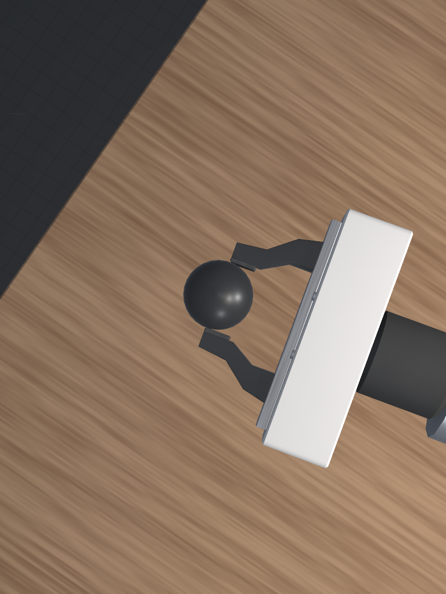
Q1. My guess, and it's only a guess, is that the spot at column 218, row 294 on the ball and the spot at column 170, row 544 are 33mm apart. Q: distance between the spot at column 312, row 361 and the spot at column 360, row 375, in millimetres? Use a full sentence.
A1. The vector from the spot at column 312, row 361 to the spot at column 360, row 375 has a length of 27mm.

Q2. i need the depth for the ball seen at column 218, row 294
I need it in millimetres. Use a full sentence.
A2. Relative to the camera, the ball seen at column 218, row 294 sits at a depth of 522mm.

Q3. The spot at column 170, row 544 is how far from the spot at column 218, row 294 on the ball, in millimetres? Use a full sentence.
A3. The segment joining the spot at column 218, row 294 on the ball and the spot at column 170, row 544 has a length of 374mm.

